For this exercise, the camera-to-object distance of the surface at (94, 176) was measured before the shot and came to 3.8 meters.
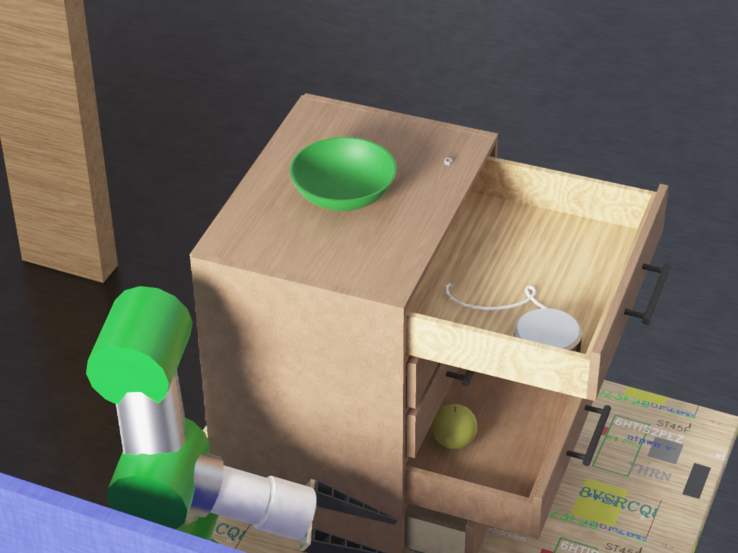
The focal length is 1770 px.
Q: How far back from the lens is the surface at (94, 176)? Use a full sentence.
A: Seen from the camera, the surface at (94, 176) lies at a depth of 3.8 meters.
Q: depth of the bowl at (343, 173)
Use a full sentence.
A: The distance from the camera to the bowl at (343, 173) is 2.34 meters.
